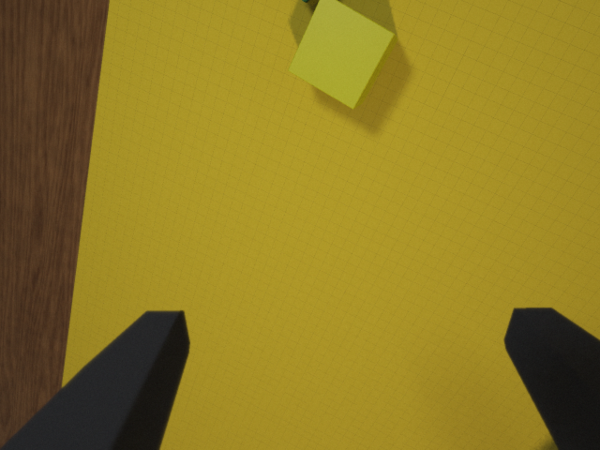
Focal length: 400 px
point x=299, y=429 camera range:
529 millimetres.
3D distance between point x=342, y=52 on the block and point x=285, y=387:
403 millimetres.
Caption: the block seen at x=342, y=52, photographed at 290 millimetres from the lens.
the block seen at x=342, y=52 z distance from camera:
290 millimetres.
